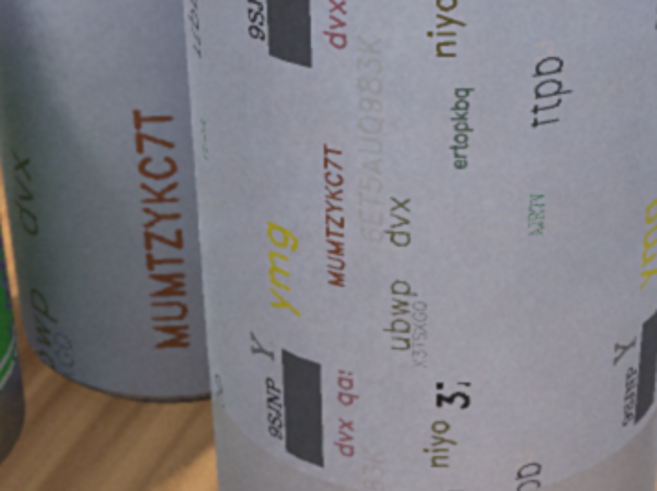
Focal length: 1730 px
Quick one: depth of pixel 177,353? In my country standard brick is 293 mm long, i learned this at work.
332 mm
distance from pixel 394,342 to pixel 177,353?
97 mm
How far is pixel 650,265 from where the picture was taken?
252 mm
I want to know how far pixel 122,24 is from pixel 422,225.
86 mm
